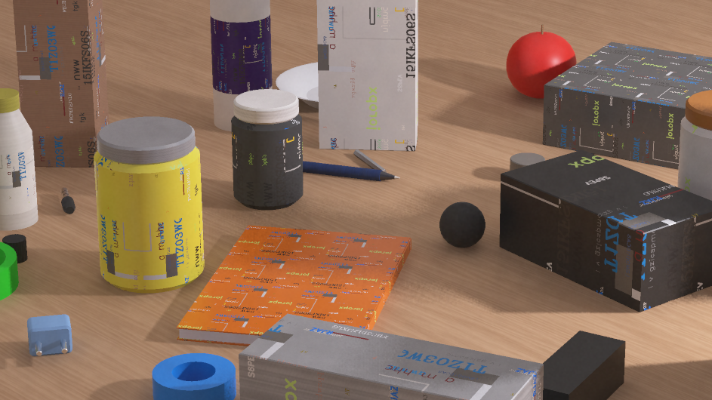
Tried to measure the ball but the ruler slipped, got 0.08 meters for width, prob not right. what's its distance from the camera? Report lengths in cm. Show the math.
Actual span ≈ 3.9 cm
Edge pixels: (439, 224), (485, 224)
Span in pixels = 485 - 439 = 46 px
Focal length ≈ 1970 px
Distance from the camera = focal length × actual span / span in pixels = 1970 × 3.9 / 46 = 167.0 cm
